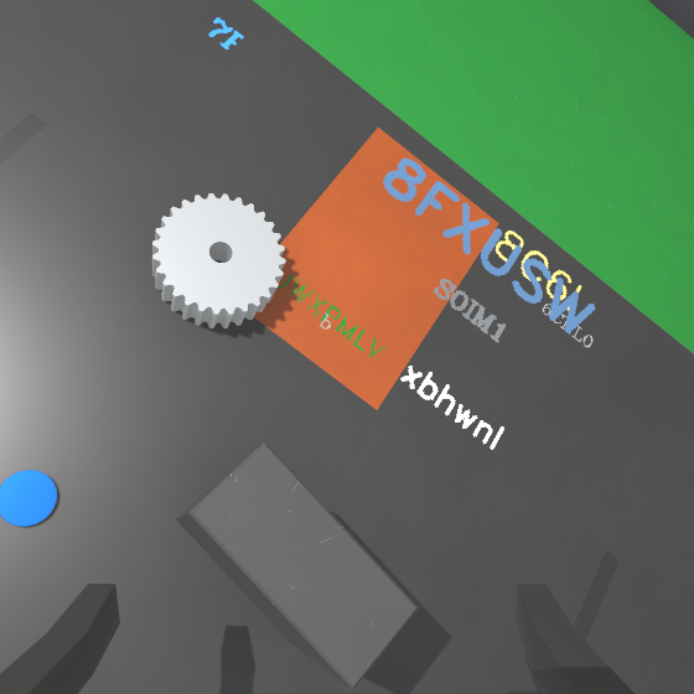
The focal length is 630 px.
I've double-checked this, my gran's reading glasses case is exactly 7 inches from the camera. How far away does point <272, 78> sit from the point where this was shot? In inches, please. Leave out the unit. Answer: 12.3
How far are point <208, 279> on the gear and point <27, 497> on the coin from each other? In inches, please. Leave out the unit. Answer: 4.1
